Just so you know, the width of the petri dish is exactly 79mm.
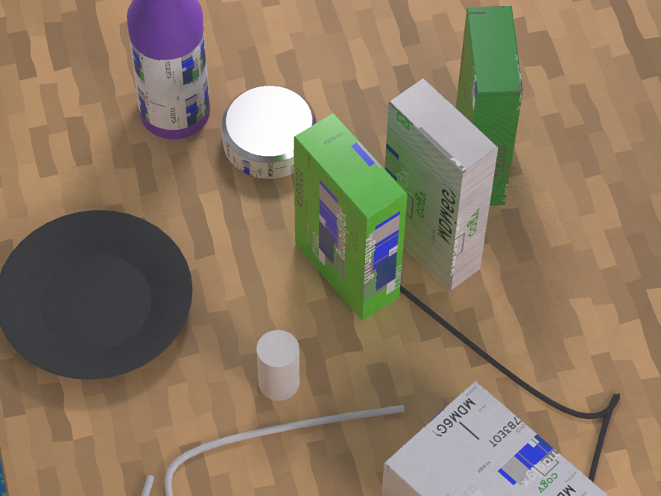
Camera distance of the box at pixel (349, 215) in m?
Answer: 1.51
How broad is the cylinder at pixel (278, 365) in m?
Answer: 0.03
